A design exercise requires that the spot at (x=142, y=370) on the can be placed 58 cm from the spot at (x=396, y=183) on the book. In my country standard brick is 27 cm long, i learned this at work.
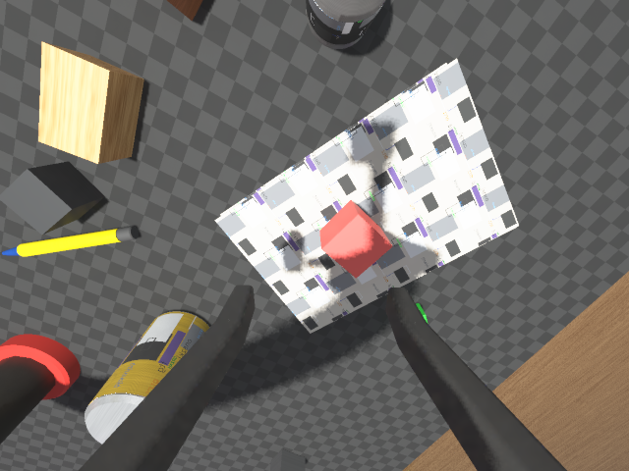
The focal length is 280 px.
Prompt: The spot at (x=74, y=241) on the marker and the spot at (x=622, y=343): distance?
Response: About 183.9 cm.

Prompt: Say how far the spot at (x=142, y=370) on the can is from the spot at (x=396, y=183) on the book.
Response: About 27.5 cm.

